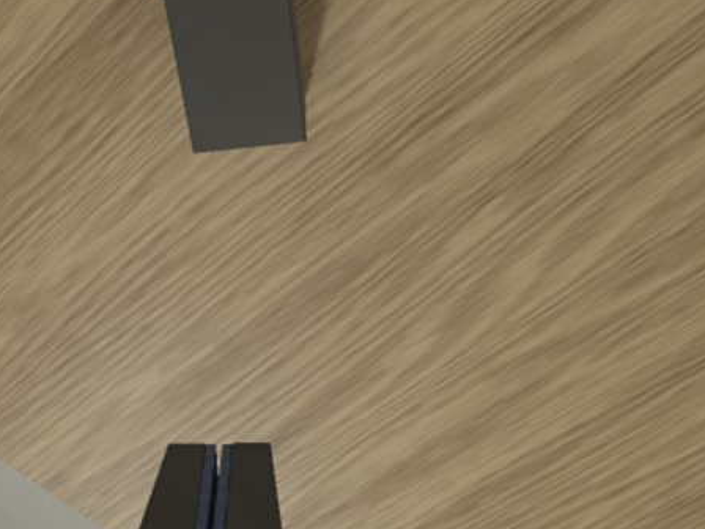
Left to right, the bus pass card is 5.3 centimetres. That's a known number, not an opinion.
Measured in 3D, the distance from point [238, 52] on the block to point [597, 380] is 23.9 centimetres.
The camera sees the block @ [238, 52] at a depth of 27 centimetres.
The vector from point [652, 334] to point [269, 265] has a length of 17.9 centimetres.
